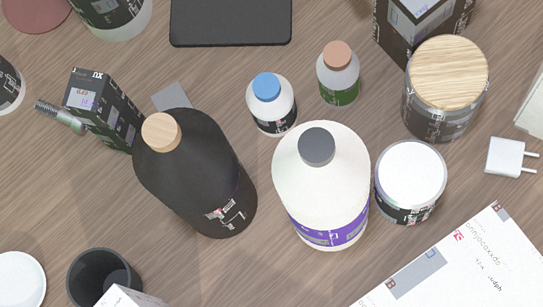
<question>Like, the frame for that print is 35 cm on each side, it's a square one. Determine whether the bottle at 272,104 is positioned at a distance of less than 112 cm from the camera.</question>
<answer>yes</answer>
